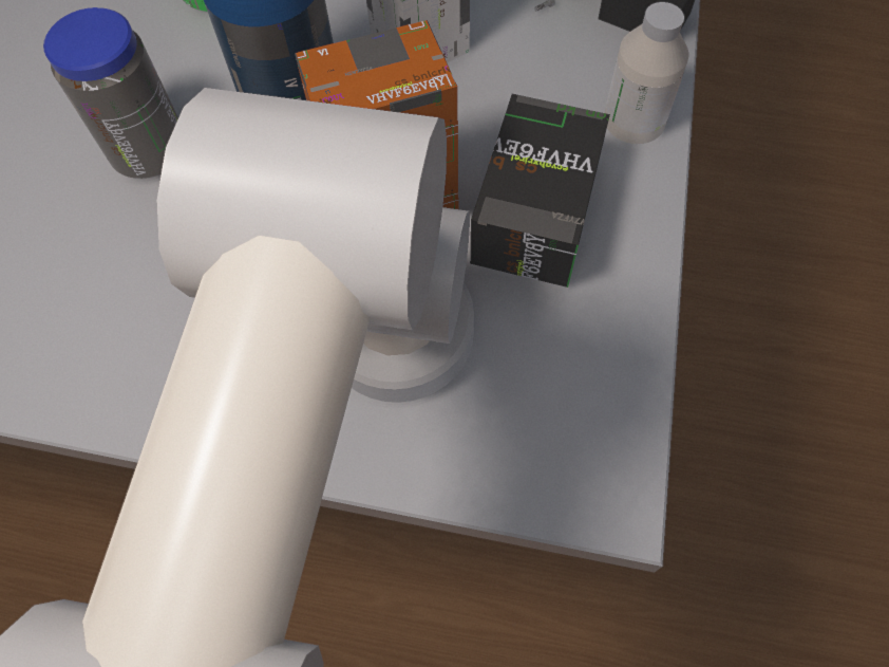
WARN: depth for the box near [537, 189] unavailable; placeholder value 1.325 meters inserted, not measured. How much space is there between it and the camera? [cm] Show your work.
Physical size ≈ 8.1 cm
Edge pixels: (484, 175), (588, 200)
Size in pixels = √((588 − 484)² + (200 − 175)²) = 107 px
Focal length ≈ 800 px
Depth = focal length × physical size / size in pixels = 800 × 8.1 / 107 = 60.6 cm
